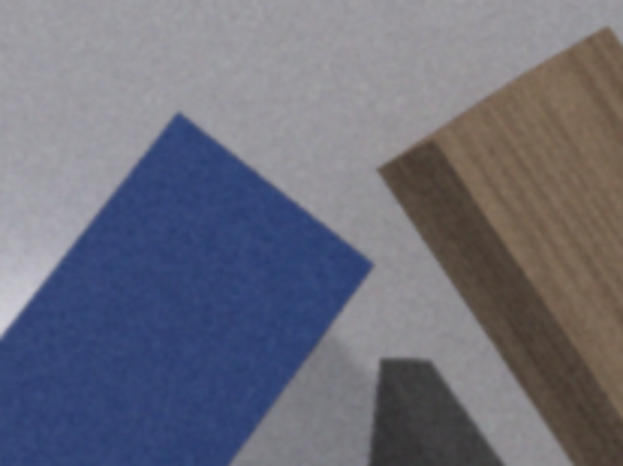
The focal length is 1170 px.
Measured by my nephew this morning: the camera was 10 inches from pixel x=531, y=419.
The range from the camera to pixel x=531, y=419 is 10 inches.
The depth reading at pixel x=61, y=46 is 9 inches.
